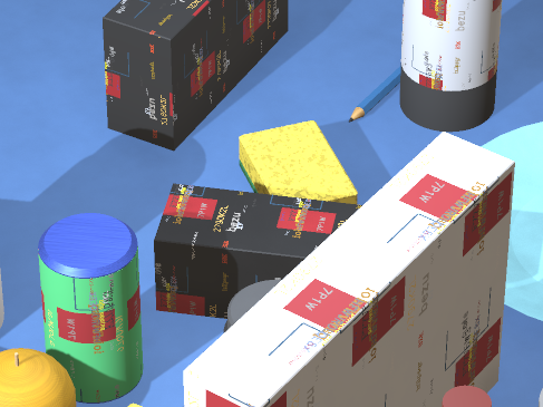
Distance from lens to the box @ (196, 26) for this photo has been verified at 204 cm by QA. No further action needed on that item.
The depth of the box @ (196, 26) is 204 cm.
